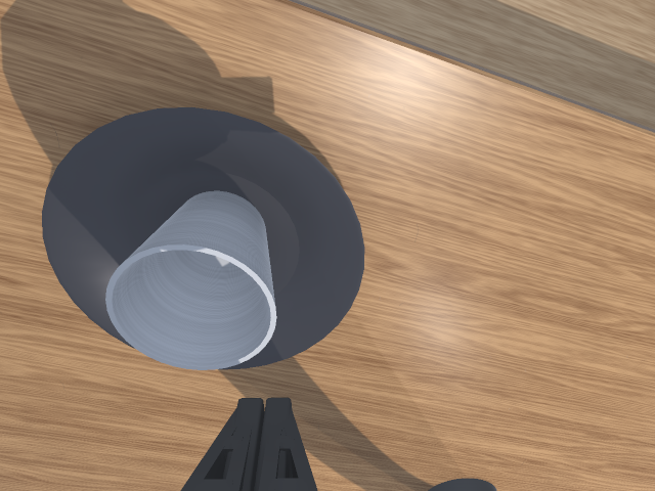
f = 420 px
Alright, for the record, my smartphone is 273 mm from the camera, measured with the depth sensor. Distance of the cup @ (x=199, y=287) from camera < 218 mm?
No

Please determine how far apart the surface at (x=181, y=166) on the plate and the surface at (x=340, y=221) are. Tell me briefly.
Estimated: 104 mm.

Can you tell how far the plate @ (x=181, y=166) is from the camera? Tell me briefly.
Roughly 261 mm from the viewpoint.

